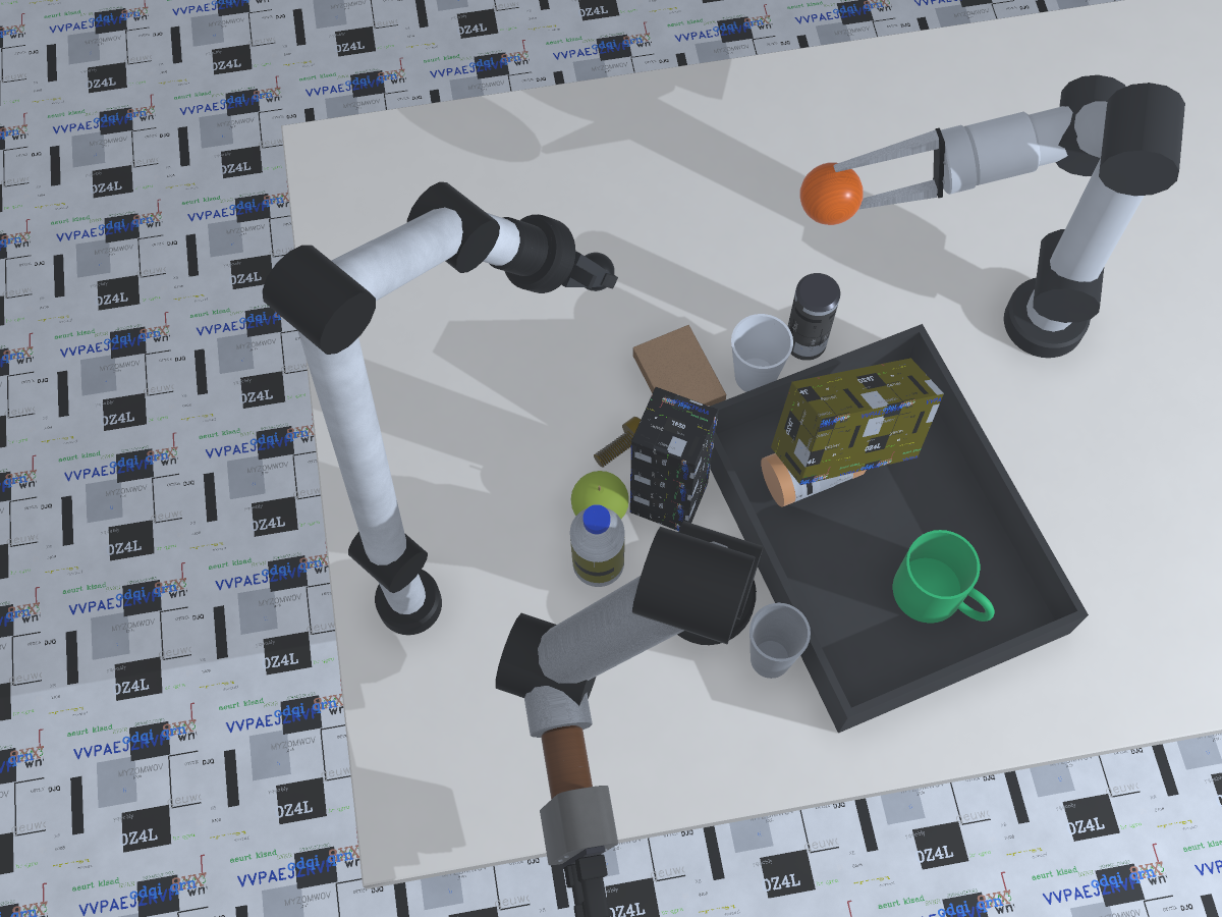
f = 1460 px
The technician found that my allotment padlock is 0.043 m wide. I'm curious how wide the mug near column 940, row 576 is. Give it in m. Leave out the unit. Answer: 0.1
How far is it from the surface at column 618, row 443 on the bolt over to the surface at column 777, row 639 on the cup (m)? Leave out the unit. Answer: 0.3
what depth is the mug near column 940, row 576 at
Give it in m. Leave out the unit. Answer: 1.73
